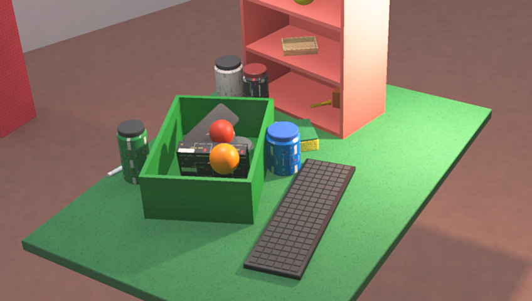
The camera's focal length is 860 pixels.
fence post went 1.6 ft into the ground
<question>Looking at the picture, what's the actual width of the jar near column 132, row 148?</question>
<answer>0.2 ft</answer>
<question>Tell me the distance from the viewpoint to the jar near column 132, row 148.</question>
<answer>6.8 ft</answer>
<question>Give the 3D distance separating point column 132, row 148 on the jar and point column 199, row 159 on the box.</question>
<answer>0.5 ft</answer>
